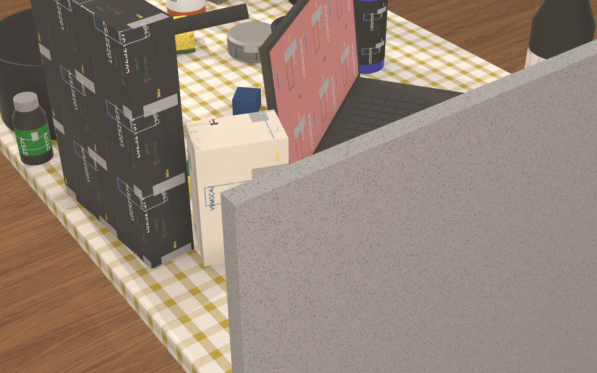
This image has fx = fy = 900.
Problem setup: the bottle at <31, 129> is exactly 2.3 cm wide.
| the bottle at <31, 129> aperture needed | 2.3 cm. |
